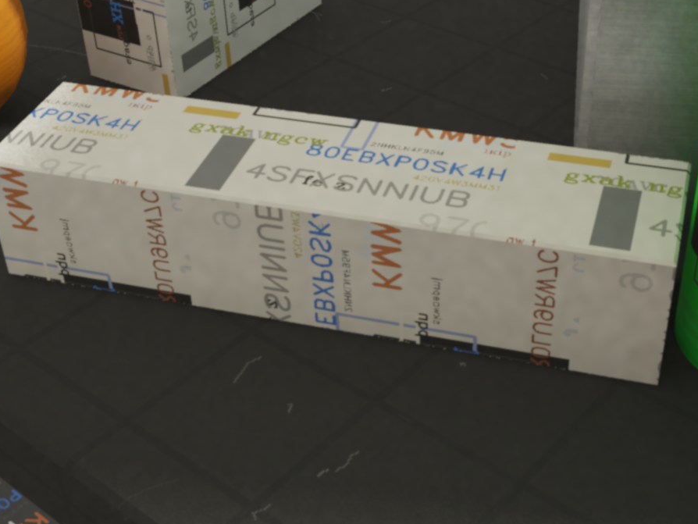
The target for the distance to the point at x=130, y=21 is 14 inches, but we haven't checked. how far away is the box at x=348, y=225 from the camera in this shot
11 inches.
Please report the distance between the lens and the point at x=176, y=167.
12 inches.
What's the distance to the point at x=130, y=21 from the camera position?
16 inches.
